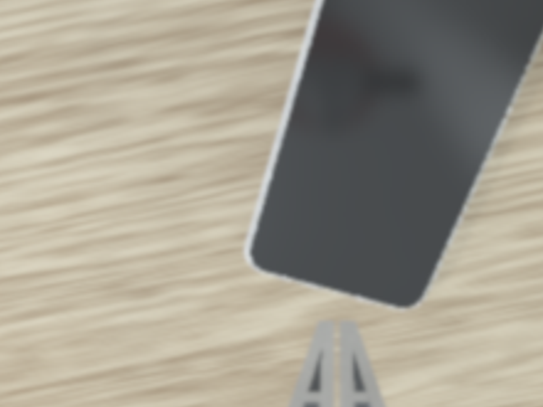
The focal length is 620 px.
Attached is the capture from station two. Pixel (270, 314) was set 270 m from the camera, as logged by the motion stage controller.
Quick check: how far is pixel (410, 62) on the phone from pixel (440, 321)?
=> 114 millimetres
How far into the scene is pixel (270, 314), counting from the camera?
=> It looks closer to 267 millimetres, so I'd double-check that 270 m.
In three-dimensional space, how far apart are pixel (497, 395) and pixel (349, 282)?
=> 98 millimetres
